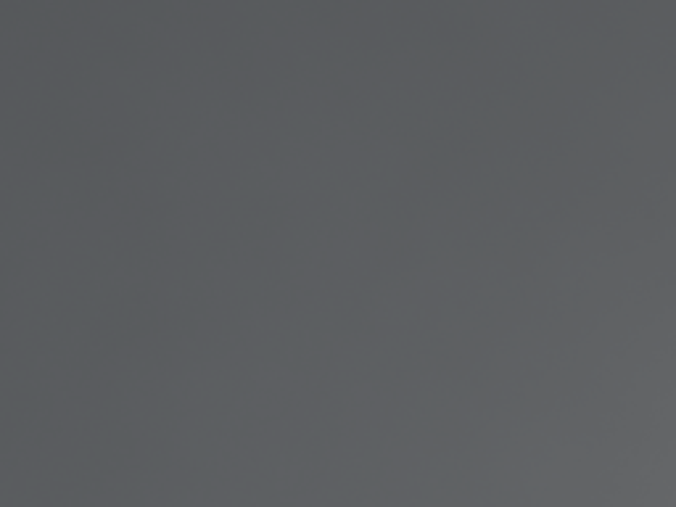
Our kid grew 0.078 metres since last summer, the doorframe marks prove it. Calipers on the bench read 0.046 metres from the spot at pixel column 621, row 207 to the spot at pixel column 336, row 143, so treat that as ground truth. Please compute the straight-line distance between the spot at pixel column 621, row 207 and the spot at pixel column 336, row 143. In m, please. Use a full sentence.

The 3D distance between the spot at pixel column 621, row 207 and the spot at pixel column 336, row 143 comes to 0.046 metres.

